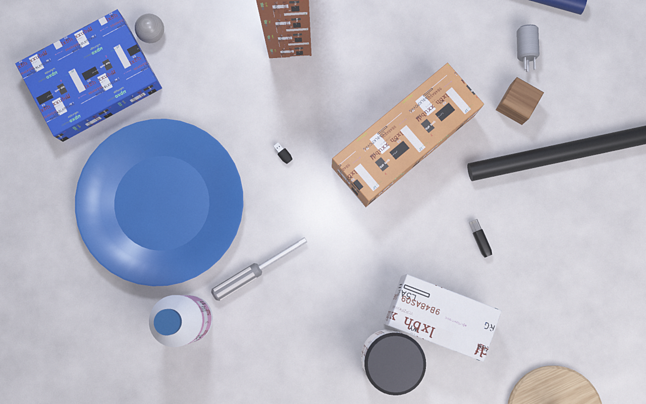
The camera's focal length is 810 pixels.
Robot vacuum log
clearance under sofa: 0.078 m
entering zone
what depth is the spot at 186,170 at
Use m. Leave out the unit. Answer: 1.093
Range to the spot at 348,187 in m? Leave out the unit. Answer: 1.088
